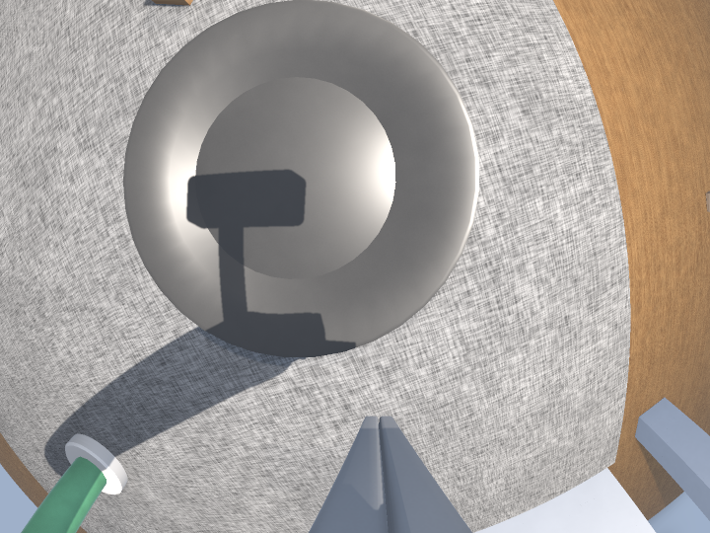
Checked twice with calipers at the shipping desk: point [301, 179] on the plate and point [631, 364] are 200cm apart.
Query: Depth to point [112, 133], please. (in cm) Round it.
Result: 19cm
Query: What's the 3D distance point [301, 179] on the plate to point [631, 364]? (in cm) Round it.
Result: 200cm
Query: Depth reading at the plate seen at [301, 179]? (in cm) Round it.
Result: 20cm
